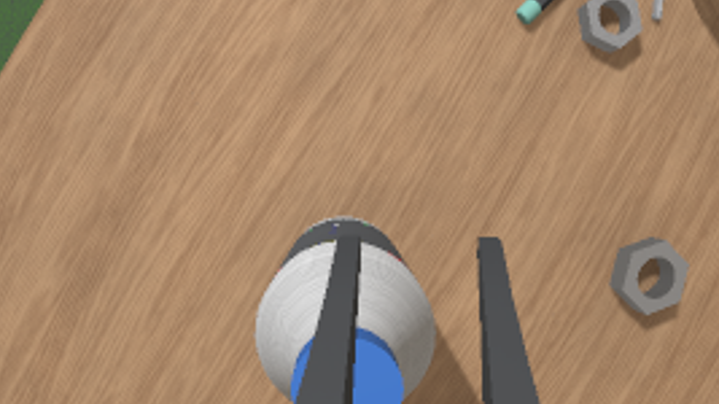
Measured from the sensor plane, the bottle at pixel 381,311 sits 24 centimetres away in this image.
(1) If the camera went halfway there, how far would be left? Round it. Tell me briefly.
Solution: That comes to 12 centimetres.
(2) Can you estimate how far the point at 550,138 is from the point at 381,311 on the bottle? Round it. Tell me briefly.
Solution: Straight line: 23 centimetres.
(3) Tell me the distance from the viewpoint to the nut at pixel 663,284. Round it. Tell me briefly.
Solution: Depth: 42 centimetres.
